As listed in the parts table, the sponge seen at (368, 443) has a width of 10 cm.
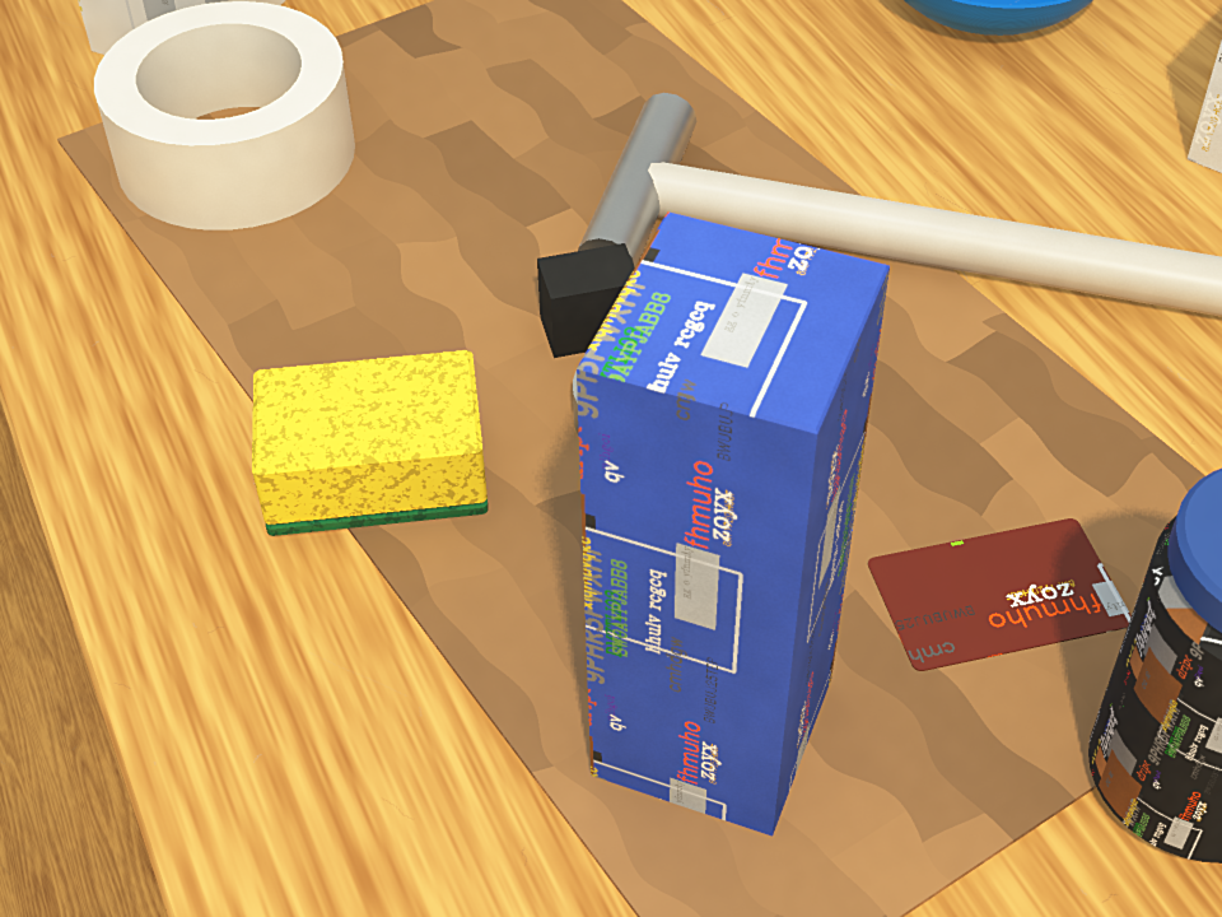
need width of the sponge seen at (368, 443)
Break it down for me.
Actual size = 10.0 cm (your figure)
Answer: 10.0 cm
